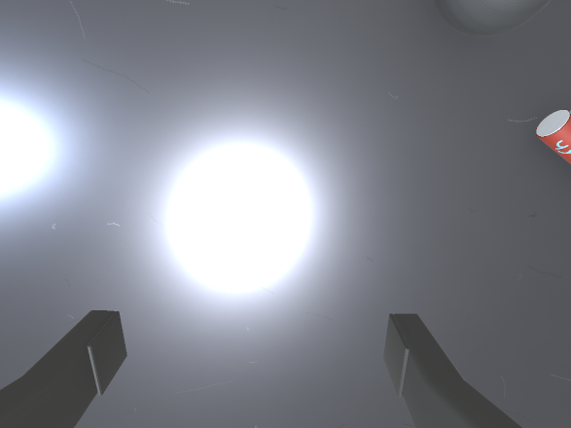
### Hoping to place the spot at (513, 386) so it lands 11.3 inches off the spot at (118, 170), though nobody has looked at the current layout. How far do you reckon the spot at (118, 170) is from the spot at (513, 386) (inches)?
about 9.7 inches

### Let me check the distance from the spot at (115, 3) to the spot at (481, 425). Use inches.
about 7 inches

